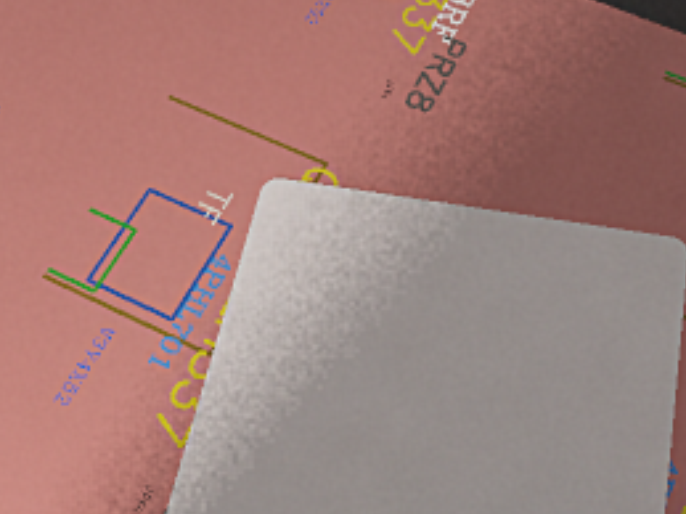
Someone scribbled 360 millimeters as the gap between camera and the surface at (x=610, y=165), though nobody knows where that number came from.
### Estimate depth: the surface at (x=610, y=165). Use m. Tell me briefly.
0.483 metres, roughly.

